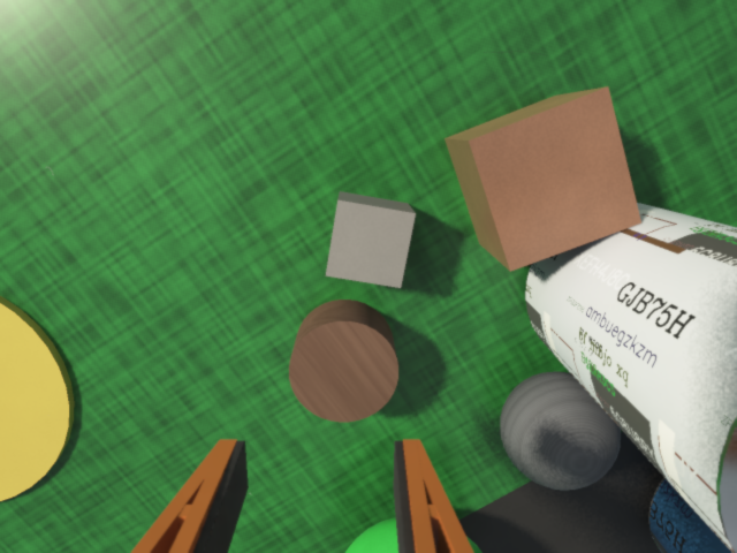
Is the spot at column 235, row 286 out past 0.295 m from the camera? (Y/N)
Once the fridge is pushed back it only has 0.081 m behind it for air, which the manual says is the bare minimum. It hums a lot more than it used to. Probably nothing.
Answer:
N
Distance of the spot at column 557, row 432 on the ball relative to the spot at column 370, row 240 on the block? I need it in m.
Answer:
0.091 m
